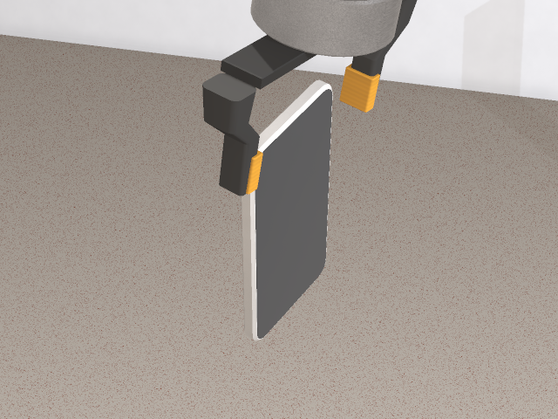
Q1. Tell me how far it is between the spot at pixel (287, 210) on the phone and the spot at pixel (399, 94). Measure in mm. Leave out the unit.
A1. 2883

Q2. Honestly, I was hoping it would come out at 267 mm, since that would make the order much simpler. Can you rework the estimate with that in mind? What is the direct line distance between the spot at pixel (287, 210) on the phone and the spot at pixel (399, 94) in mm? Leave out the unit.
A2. 2883

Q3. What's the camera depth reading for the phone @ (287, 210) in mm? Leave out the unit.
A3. 701

